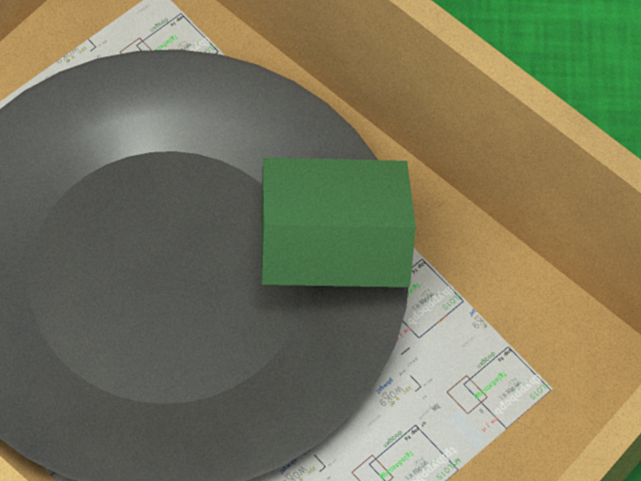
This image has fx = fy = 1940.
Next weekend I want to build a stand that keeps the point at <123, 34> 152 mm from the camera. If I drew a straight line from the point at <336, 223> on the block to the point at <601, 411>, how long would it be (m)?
0.164 meters.
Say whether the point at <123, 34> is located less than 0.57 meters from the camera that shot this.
No.
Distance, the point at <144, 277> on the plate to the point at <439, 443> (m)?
0.165 meters.
